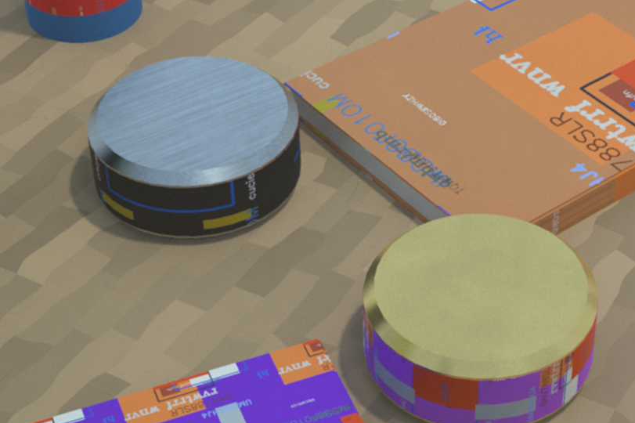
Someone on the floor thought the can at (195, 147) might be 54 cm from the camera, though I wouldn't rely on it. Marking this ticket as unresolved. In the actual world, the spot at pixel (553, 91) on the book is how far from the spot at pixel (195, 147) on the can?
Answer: About 16.2 cm.
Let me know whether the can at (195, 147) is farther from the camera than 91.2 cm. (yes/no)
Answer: No.
